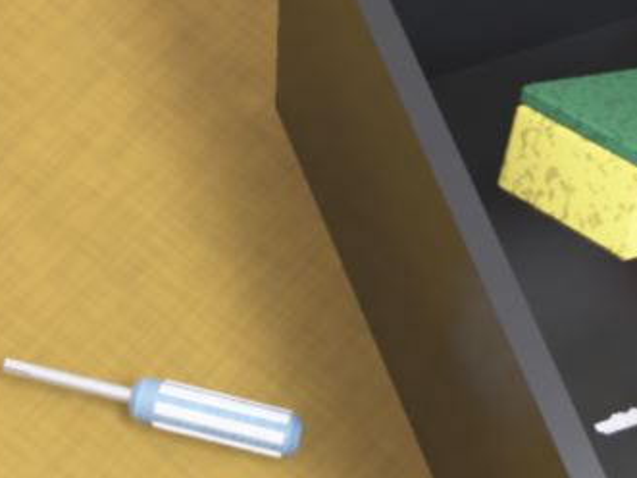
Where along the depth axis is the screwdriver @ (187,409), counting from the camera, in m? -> 0.941 m.
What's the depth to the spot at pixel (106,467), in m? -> 0.947 m.
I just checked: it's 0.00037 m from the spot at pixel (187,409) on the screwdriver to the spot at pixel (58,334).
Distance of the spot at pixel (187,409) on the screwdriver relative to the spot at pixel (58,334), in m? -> About 0.061 m, going by the photo. Is 0.00037 m a typo?
